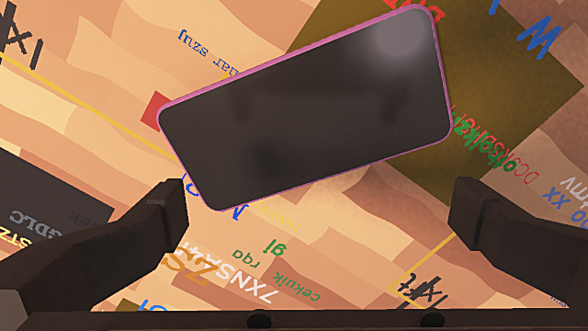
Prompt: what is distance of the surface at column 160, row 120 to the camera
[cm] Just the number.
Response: 18.7

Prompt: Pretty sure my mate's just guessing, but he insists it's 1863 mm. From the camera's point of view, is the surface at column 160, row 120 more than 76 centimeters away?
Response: No

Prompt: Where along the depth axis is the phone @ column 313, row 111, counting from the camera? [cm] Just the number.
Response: 18.1

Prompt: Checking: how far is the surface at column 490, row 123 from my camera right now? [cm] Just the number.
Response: 18.8

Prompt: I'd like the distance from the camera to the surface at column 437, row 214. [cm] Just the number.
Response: 21.7

